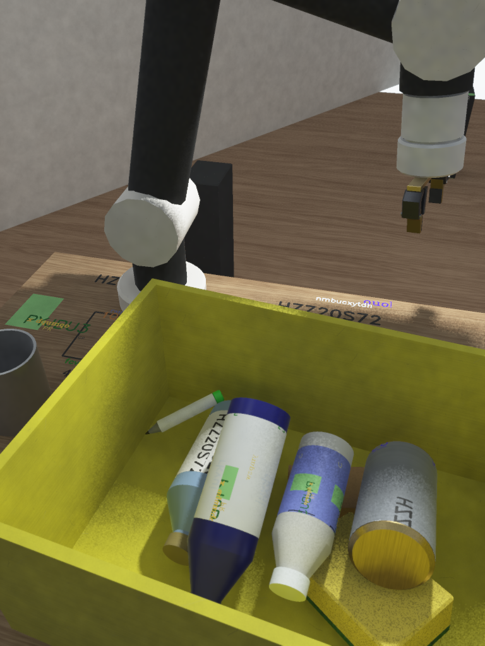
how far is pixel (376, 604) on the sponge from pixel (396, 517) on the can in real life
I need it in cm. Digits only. 7.3
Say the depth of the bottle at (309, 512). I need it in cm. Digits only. 46.1
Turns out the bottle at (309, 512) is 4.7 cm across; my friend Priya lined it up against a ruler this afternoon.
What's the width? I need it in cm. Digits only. 4.7
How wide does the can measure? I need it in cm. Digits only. 6.2
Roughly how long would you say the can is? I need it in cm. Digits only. 12.4
